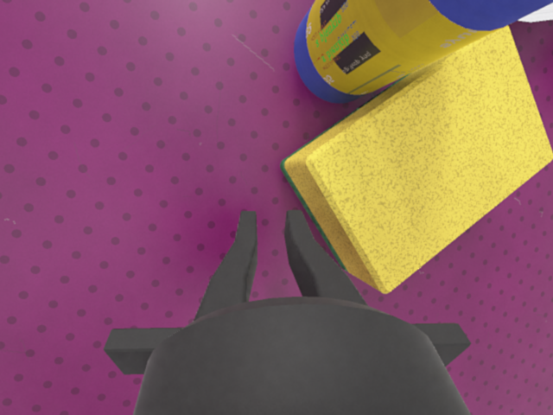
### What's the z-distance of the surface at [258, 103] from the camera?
12.7cm

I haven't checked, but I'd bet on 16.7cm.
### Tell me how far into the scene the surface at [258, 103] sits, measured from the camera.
12.7cm

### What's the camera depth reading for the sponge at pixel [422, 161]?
11.8cm

